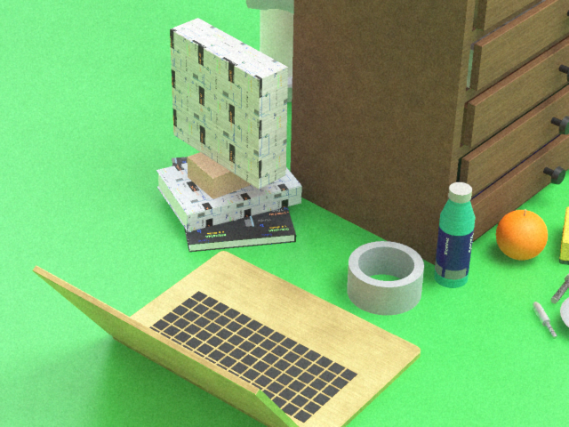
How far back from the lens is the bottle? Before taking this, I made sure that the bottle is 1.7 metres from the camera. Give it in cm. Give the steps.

Depth = 170.0 cm (given)
Answer: 170.0 cm
